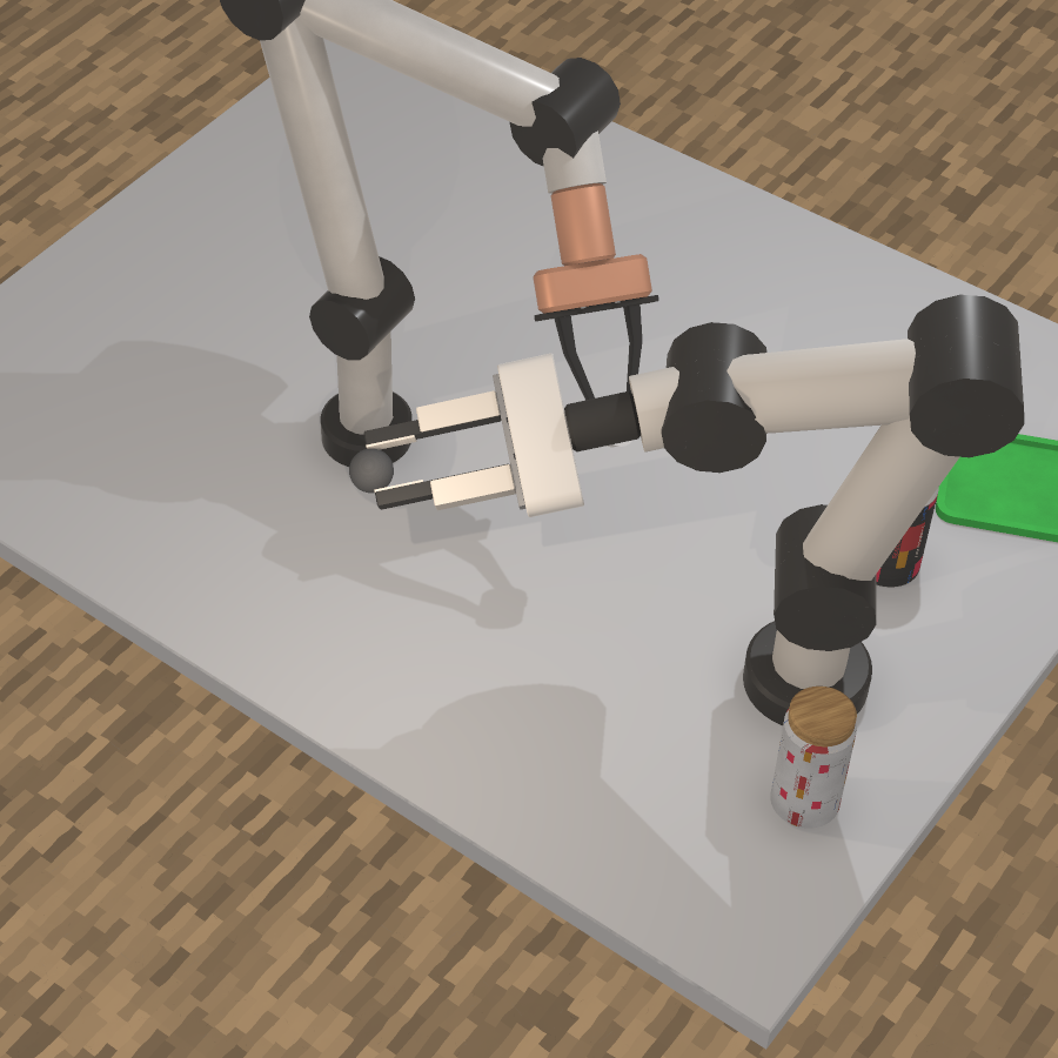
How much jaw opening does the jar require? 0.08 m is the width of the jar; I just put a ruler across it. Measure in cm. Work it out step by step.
Physical span = 8.0 cm (your figure)
There's nothing to calculate: the width is 8.0 cm.
